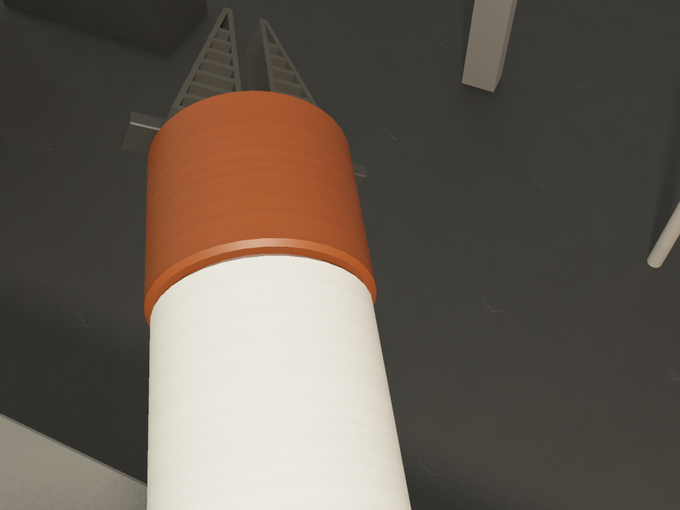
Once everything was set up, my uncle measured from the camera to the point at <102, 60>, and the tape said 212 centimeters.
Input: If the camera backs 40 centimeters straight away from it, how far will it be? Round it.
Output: 252 centimeters
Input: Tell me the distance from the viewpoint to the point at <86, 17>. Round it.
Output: 214 centimeters
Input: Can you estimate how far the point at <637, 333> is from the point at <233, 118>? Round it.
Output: 149 centimeters
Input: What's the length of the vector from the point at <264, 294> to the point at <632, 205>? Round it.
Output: 173 centimeters
